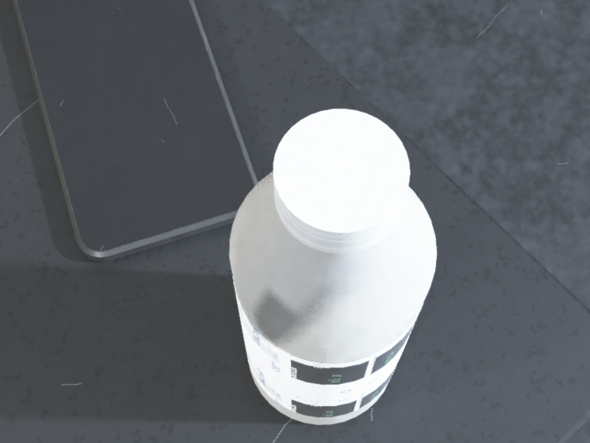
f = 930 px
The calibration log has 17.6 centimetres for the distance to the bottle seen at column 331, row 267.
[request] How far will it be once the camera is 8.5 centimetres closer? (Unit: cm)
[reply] 9.1 centimetres
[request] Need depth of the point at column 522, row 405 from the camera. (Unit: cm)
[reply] 27.7 centimetres
